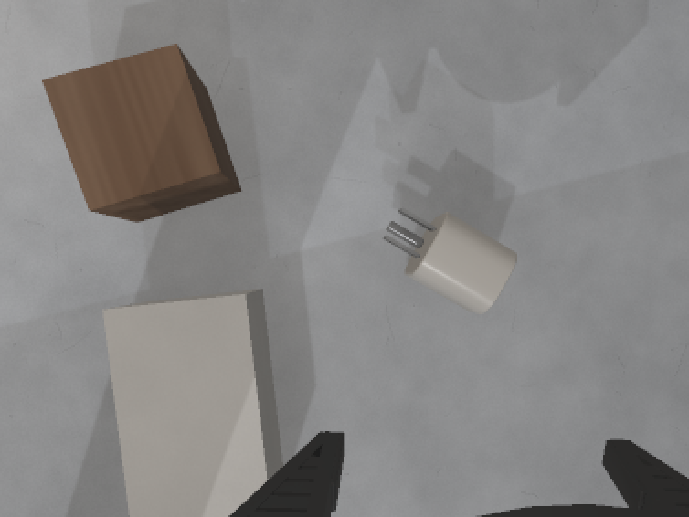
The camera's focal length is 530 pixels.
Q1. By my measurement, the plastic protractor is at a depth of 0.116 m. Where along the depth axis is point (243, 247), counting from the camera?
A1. 0.236 m

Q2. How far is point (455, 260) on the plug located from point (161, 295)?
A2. 0.127 m

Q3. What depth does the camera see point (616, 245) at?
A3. 0.241 m

